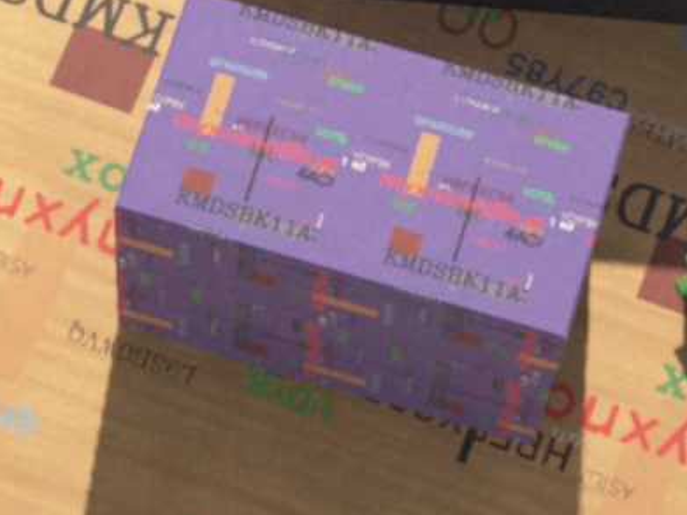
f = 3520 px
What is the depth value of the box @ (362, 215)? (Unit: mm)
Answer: 868 mm.
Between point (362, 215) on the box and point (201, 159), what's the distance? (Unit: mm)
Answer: 43 mm.
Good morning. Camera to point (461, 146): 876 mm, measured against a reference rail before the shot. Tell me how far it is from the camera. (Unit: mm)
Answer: 876 mm.
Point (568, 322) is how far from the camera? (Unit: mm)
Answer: 861 mm.
